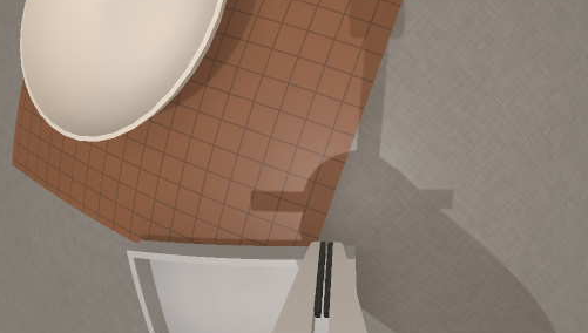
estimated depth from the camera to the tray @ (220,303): 24.6 centimeters
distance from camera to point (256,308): 24.1 centimeters
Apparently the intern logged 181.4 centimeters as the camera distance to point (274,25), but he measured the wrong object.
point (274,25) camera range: 21 centimeters
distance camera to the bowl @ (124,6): 22.2 centimeters
